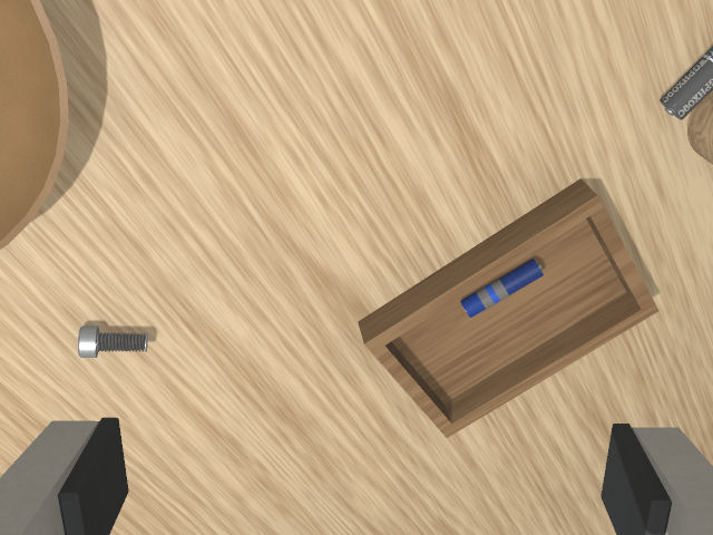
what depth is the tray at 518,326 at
16.4in.
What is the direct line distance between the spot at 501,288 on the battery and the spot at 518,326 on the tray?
1.5in.
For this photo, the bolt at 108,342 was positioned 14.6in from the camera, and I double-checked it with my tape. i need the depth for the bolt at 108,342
14.6in.
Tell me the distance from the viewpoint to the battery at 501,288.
15.4in.
